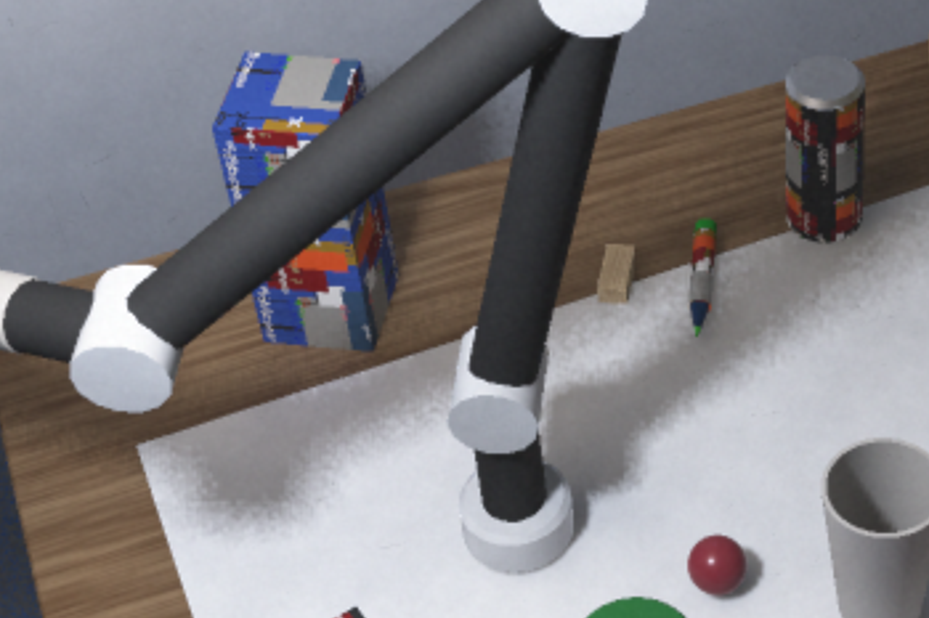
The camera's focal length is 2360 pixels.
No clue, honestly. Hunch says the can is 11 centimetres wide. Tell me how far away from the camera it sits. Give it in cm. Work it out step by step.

Actual size: about 5.1 cm
Edges: (786, 149), (863, 149)
Size in the image = 863 - 786 = 77 px
Depth = focal length * actual size / size in the image = 2360 * 5.1 / 77 = 156.3 cm
